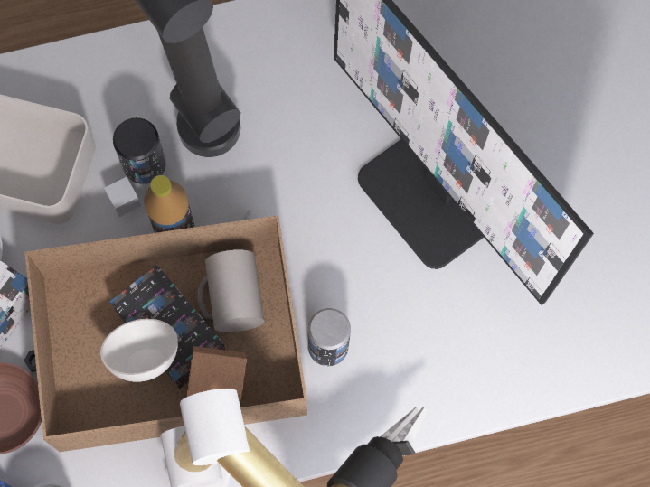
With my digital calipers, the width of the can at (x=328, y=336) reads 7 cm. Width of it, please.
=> 7 cm
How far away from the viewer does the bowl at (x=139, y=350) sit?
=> 212 cm
